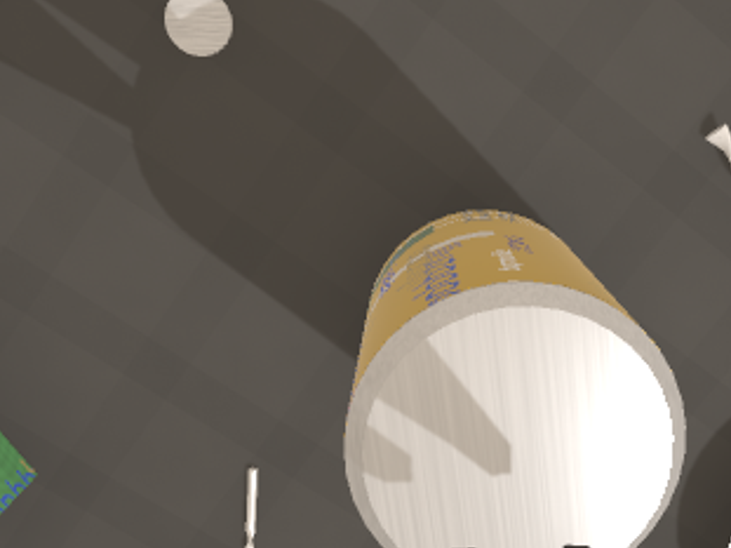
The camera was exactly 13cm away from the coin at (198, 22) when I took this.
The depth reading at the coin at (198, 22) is 13cm.
